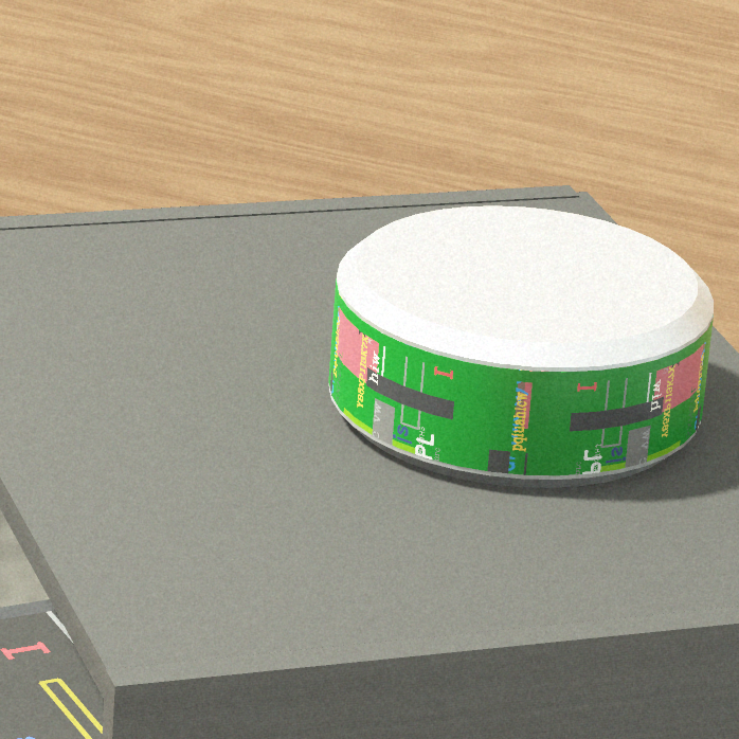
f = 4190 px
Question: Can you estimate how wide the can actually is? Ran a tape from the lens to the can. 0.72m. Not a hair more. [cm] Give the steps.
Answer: Distance from the camera = 72.0 cm (from the question)
Endpoints: (332, 329), (707, 364)
Apparent size = √((707 − 332)² + (364 − 329)²) = 377 px
Real size = distance from the camera × apparent size / focal length = 72.0 × 377 / 4190 = 6.5 cm
